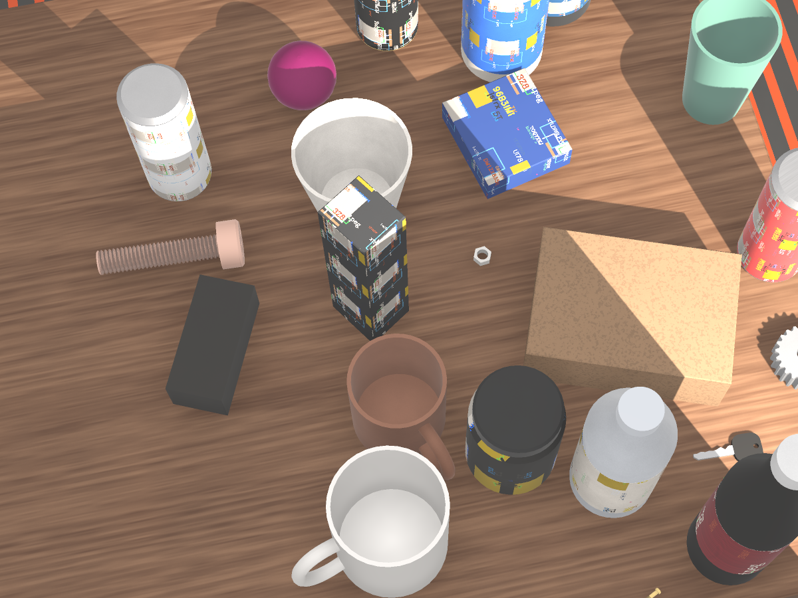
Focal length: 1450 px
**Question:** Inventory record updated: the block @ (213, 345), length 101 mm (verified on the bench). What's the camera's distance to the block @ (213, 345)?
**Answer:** 1093 mm

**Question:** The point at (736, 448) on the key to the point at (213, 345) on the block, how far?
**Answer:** 402 mm

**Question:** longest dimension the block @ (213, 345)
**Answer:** 101 mm

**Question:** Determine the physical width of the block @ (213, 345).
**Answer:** 50 mm

